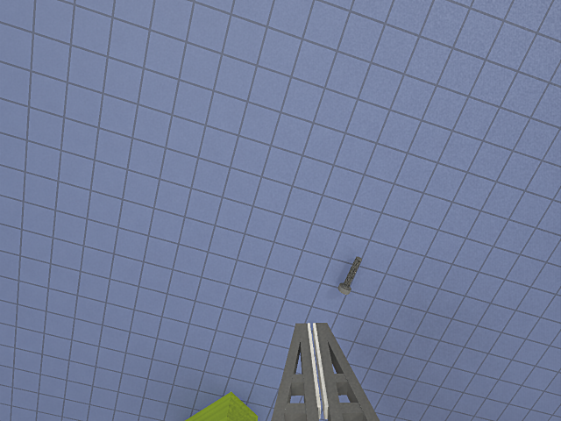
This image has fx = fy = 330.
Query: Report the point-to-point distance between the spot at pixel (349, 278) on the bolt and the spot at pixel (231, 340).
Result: 8.8 cm
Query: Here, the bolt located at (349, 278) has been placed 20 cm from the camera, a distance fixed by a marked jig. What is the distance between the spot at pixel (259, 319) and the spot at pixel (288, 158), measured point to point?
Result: 10.7 cm
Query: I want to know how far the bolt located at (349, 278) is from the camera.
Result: 20 cm
